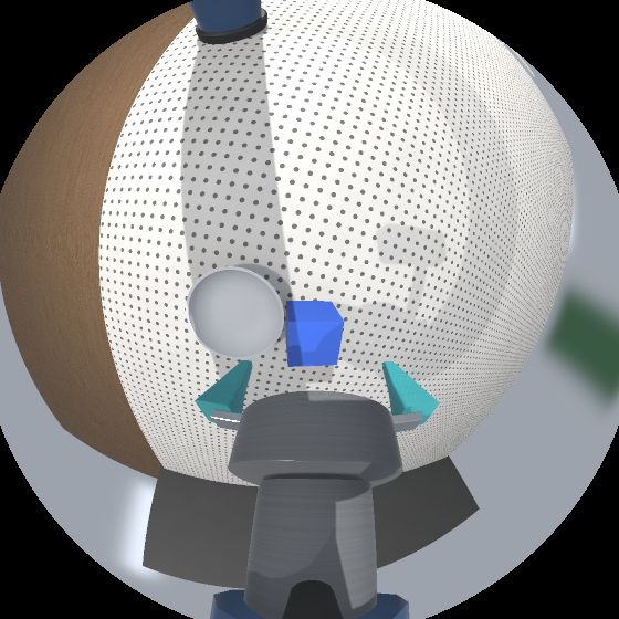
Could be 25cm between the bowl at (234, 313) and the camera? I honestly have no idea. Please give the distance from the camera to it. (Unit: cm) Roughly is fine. Approx. 21cm
